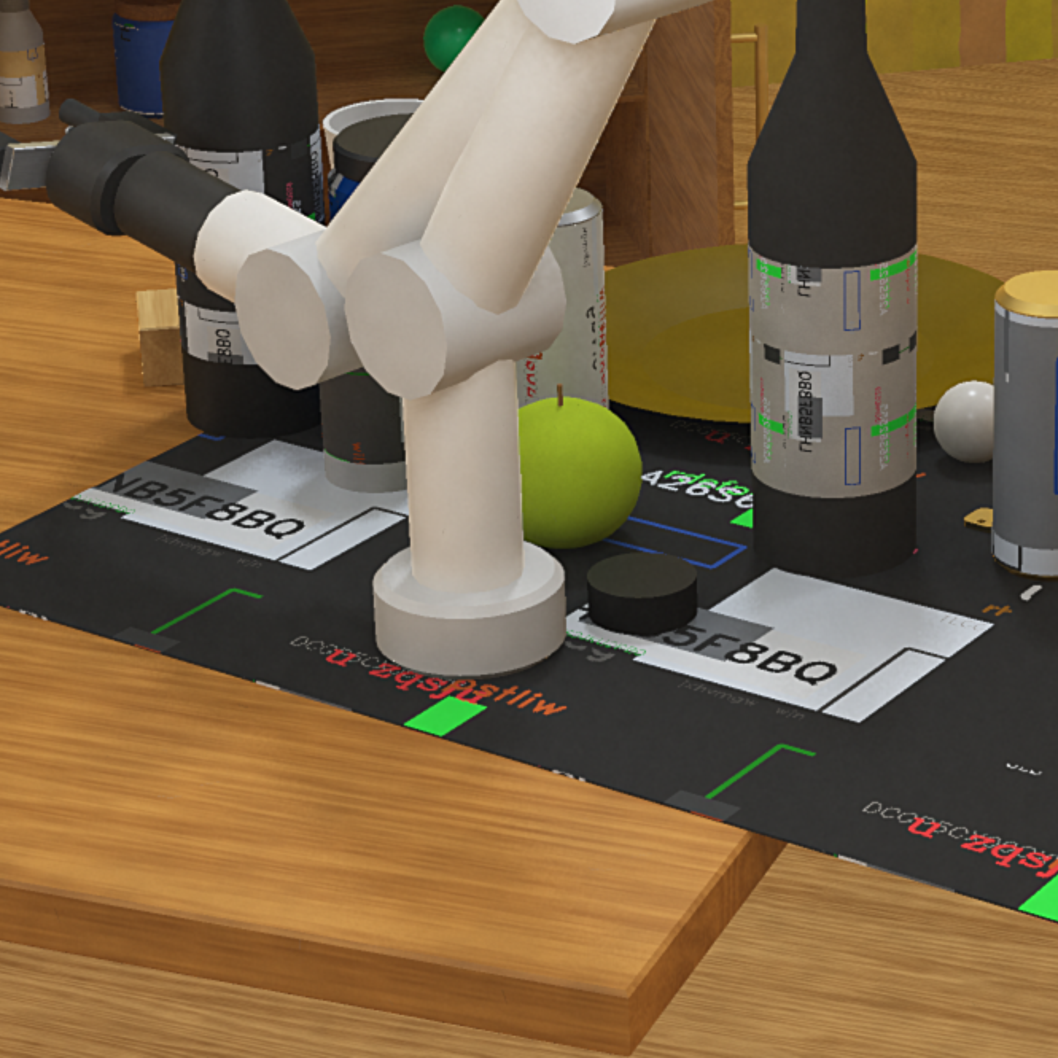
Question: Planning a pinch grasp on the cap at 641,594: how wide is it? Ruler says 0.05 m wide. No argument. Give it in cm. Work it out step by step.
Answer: Actual span ≈ 5.0 cm, as given
No estimate is needed, so the answer is 5.0 cm.
